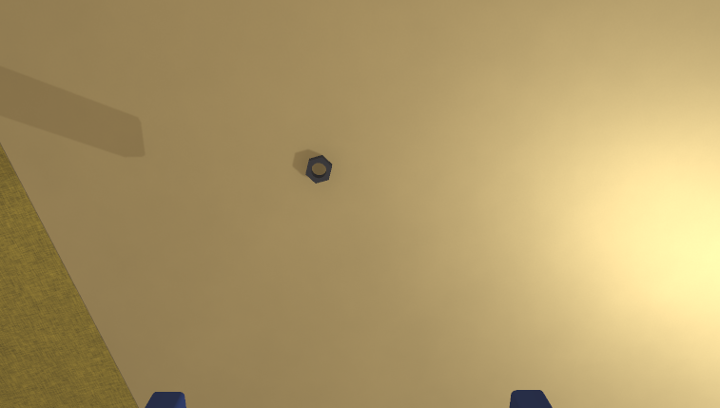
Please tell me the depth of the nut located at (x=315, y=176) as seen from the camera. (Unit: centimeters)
24.7 centimeters
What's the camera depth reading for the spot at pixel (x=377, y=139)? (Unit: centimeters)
24.8 centimeters
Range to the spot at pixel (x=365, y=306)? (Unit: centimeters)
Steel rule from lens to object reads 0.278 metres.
27.8 centimeters
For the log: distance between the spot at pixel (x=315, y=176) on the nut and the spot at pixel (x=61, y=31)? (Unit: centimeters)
14.5 centimeters
